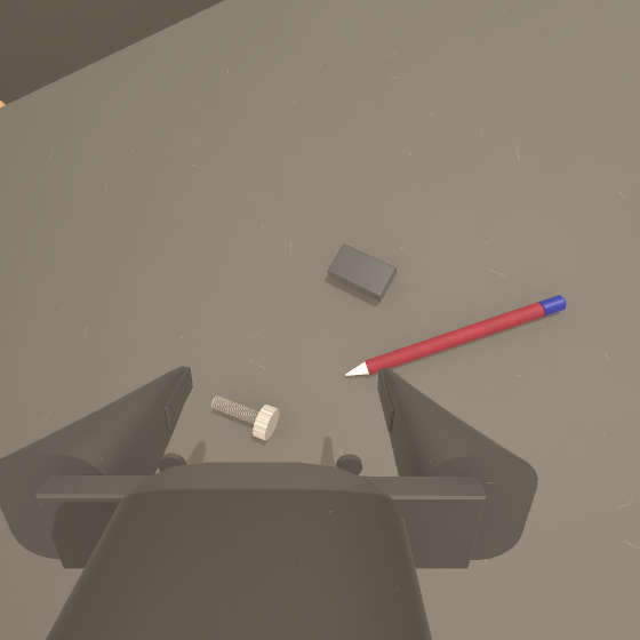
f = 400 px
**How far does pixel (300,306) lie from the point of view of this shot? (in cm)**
Pixel (300,306) sits about 25.4 cm away.

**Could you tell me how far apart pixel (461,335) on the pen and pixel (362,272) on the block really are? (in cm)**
6.7 cm

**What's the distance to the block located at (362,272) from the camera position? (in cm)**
Estimated at 23.9 cm.

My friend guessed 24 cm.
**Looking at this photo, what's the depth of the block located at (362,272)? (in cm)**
It's 23.9 cm away.

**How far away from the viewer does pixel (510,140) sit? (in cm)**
I'd say 25.3 cm.

